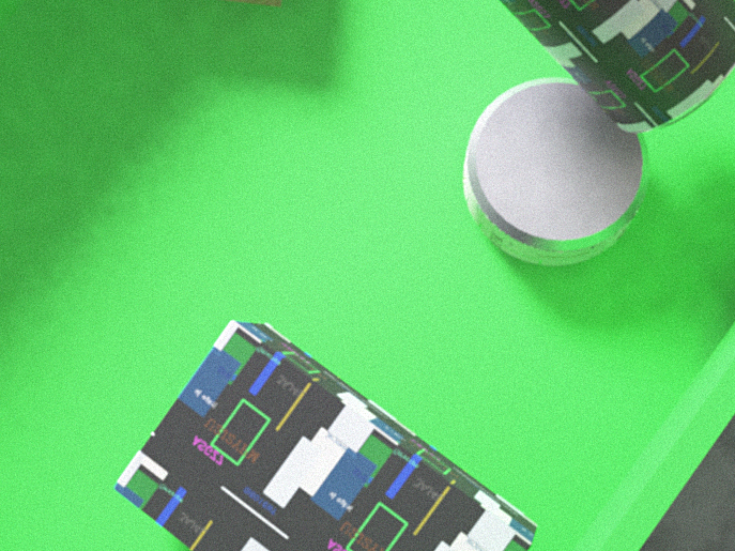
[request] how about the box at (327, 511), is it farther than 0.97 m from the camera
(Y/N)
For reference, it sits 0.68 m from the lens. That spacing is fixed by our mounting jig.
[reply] N.
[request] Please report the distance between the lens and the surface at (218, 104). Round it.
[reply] 0.82 m.
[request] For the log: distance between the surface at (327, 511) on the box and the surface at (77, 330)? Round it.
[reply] 0.2 m.
